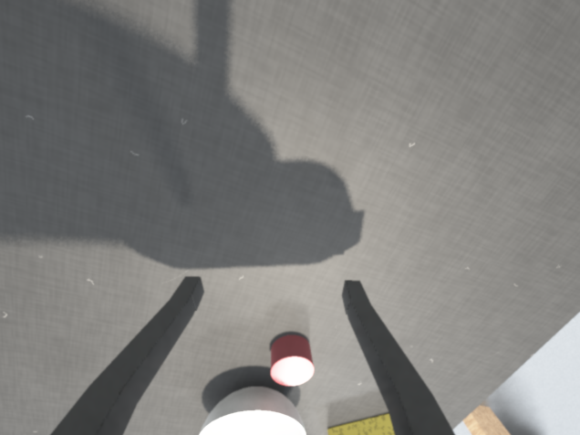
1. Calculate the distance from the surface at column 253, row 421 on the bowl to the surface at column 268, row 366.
8.3 centimeters
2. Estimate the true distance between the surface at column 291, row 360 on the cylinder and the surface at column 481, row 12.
26.6 centimeters
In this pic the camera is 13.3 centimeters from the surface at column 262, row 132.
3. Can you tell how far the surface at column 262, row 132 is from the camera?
13.3 centimeters
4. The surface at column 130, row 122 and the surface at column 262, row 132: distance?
7.2 centimeters
